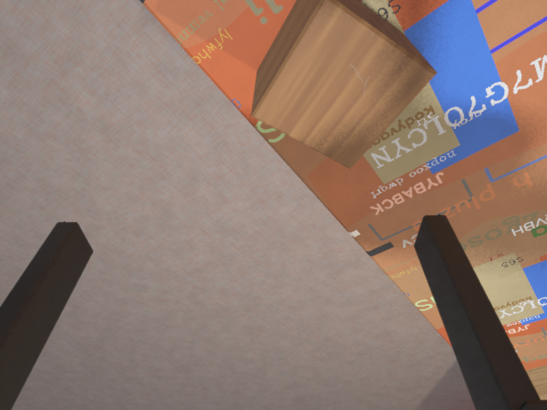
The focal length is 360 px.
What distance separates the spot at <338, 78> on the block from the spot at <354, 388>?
~2.132 m
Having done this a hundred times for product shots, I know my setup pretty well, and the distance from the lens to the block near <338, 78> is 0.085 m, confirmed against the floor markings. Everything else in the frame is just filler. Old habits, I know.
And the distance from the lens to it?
0.085 m
